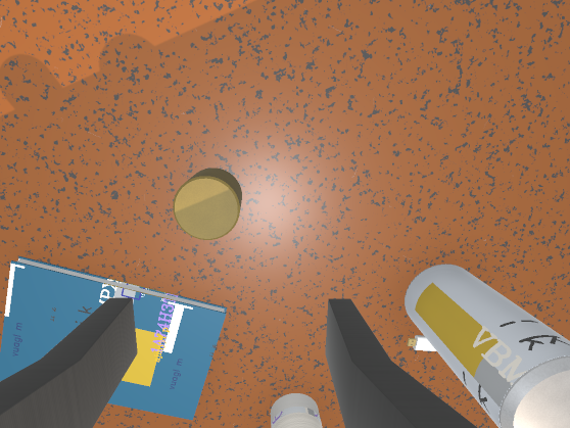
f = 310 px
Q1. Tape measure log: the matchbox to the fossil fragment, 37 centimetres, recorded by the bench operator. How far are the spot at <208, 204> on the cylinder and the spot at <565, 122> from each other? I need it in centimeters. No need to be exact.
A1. 29 centimetres

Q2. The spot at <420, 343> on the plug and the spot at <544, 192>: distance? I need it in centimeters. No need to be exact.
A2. 17 centimetres

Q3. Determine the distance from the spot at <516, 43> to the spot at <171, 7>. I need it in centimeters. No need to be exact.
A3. 26 centimetres

